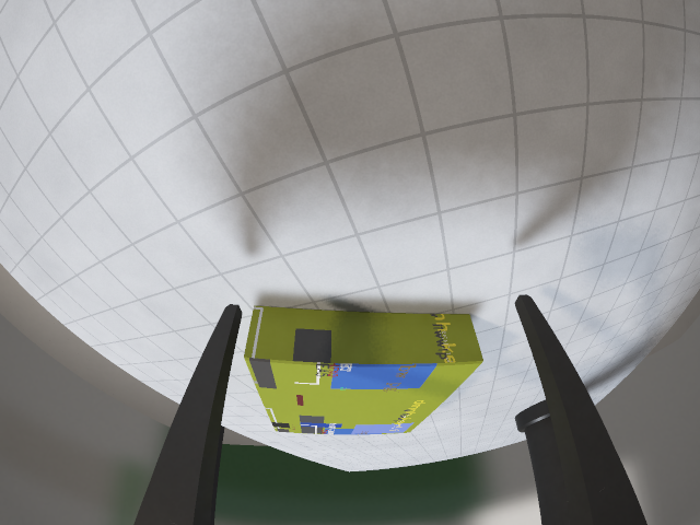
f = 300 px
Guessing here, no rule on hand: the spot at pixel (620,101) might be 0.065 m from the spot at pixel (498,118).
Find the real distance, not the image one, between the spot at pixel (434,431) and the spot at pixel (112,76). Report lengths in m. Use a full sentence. In the real scene, the spot at pixel (434,431) and the spot at pixel (112,76) are separated by 0.383 m, point to point.
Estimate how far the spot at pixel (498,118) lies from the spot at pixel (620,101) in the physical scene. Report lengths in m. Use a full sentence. The spot at pixel (620,101) and the spot at pixel (498,118) are 0.049 m apart.
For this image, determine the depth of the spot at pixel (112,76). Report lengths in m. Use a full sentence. Seen from the camera, the spot at pixel (112,76) lies at a depth of 0.055 m.
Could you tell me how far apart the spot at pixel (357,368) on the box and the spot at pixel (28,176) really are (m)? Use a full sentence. The spot at pixel (357,368) on the box and the spot at pixel (28,176) are 0.157 m apart.
